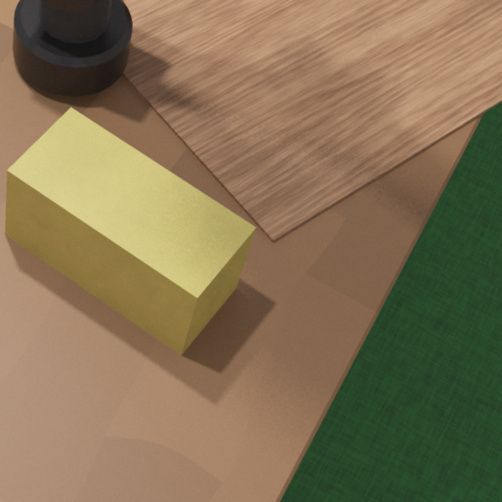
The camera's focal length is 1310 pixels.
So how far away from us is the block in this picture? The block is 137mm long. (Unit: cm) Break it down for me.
Real size = 13.7 cm (your figure)
Endpoints: (21, 156), (227, 297)
Size in pixels = √((227 − 21)² + (297 − 156)²) = 250 px
Distance from the camera = focal length × real size ÷ size in pixels = 1310 × 13.7 ÷ 250 = 71.8 cm
